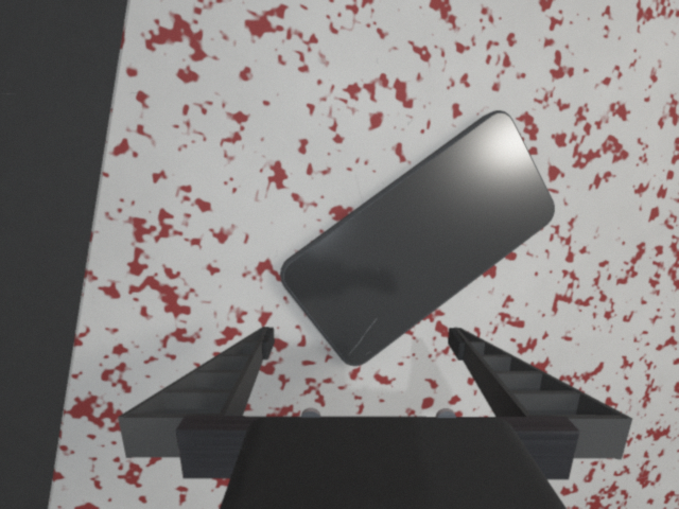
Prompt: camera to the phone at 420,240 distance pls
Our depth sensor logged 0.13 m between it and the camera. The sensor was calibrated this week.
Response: 0.13 m

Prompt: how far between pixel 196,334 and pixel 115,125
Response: about 0.079 m

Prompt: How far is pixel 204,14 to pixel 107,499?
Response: about 0.185 m

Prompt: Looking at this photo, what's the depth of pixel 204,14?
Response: about 0.11 m

